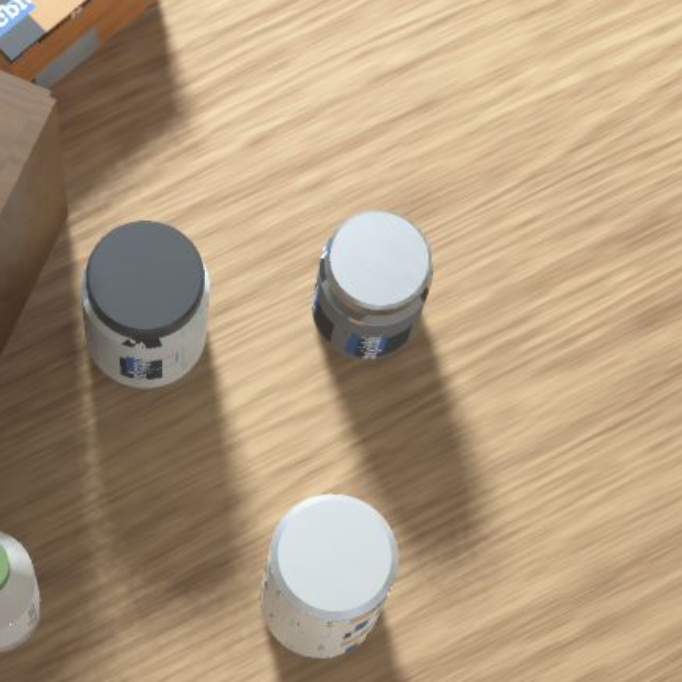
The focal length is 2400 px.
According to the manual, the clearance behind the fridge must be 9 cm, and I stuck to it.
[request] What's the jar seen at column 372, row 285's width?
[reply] 6 cm
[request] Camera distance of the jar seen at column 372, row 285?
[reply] 130 cm
